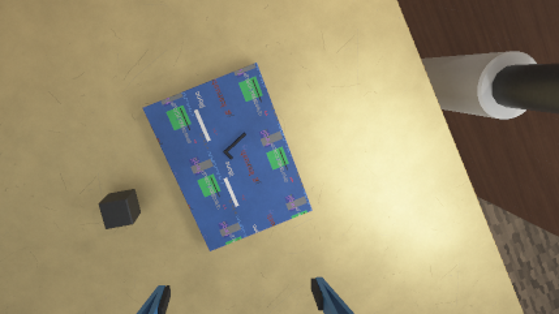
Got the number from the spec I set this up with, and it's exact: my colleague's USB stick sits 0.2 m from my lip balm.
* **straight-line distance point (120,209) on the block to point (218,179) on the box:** 0.12 m
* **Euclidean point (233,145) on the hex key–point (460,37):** 0.56 m
